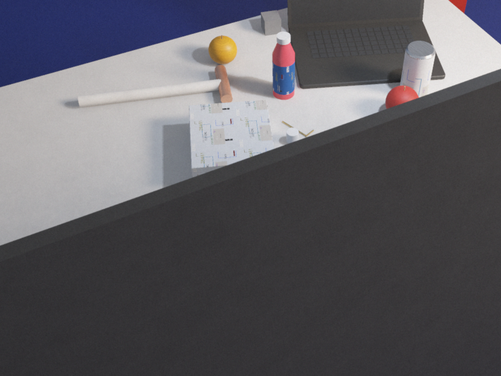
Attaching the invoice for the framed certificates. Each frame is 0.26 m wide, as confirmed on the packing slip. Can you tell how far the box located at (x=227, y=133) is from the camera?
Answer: About 1.43 m.
